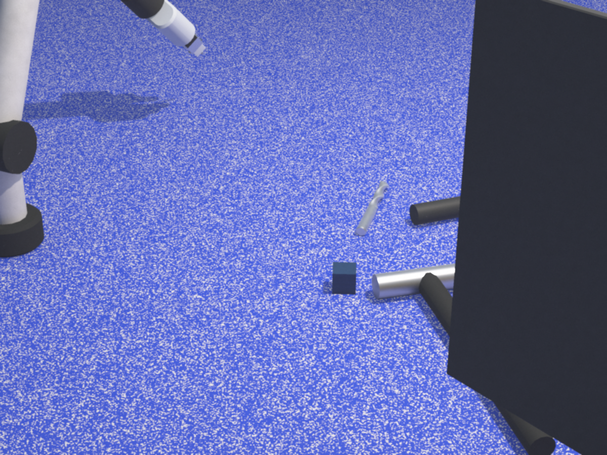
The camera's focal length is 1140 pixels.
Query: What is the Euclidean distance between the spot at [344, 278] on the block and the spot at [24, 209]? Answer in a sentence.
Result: The direct distance between the spot at [344, 278] on the block and the spot at [24, 209] works out to 14.5 inches.
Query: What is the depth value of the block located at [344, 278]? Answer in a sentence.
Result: The distance between the lens and the block located at [344, 278] is 46.6 inches.
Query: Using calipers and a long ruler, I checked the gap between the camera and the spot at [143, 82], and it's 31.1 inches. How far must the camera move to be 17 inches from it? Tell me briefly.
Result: It works out to 14.1 inches.
